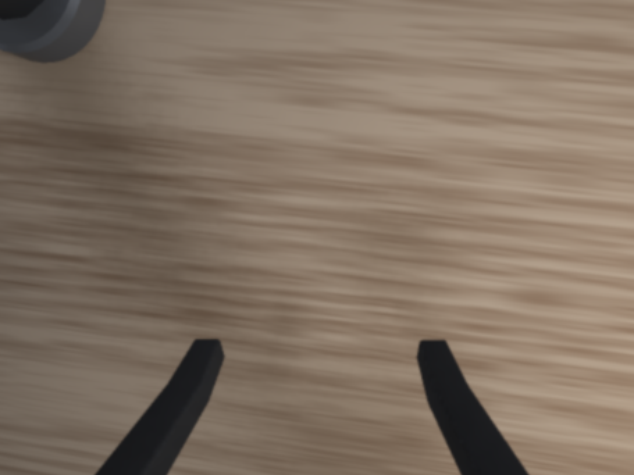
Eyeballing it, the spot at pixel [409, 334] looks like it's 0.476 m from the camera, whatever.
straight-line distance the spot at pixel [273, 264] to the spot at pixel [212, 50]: 0.14 m
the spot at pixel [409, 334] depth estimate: 0.218 m
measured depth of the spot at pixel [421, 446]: 0.232 m
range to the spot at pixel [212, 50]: 0.202 m
